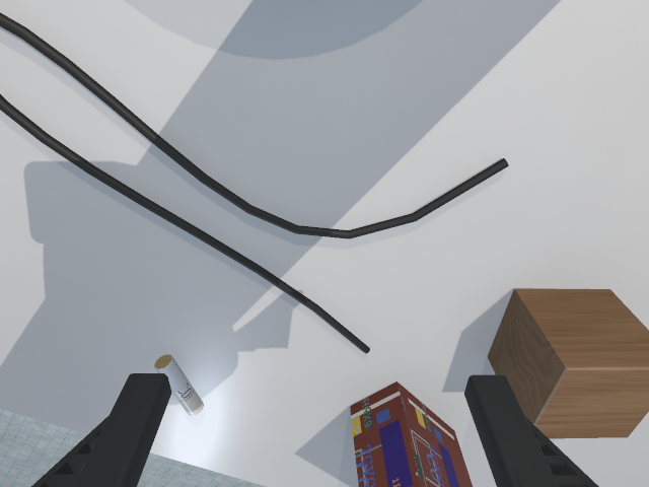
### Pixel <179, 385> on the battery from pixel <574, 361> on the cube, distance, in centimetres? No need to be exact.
20cm

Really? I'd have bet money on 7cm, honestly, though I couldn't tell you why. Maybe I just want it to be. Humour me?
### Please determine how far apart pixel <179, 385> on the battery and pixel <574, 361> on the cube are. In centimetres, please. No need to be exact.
20cm

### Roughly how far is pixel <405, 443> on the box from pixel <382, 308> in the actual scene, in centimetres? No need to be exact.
7cm

